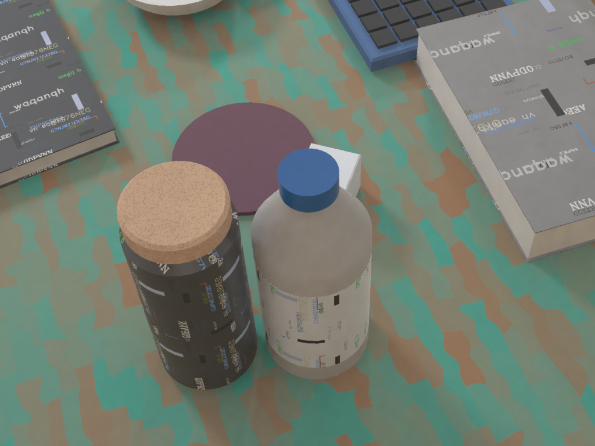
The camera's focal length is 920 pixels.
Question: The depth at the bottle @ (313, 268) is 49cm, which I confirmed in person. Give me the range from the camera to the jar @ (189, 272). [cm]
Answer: The camera is 47.3 cm from the jar @ (189, 272).

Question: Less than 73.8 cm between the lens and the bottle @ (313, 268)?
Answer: Yep.

